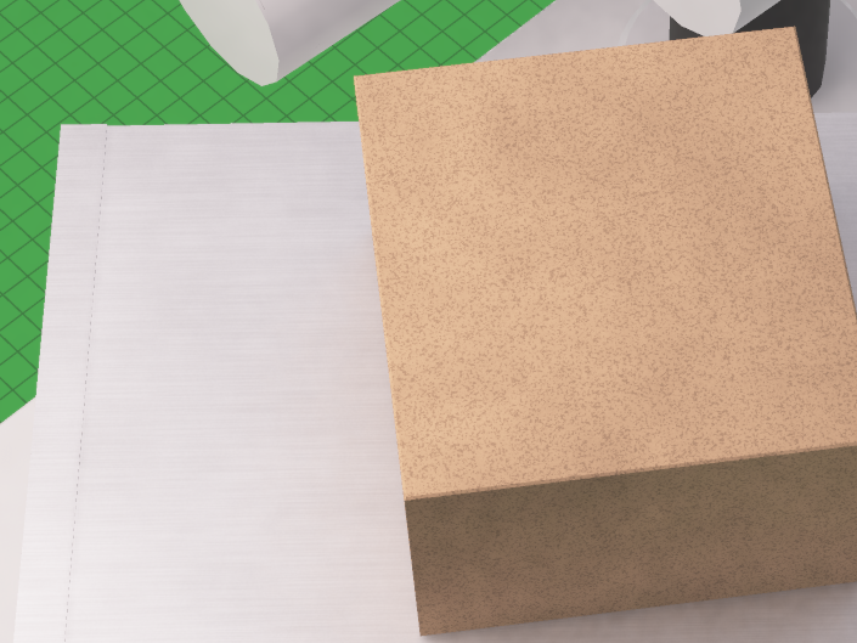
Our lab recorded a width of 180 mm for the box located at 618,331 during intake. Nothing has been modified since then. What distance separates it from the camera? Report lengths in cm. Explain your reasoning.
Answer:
True size = 18.0 cm (from the question)
Opposite edges: (386, 356), (853, 300)
Size in pixels = sqrt((853 - 386)^2 + (356 - 300)^2) = 470 px
Focal length: about 3300 px
Distance = focal length * true size / size in pixels = 3300 * 18.0 / 470 = 126.4 cm
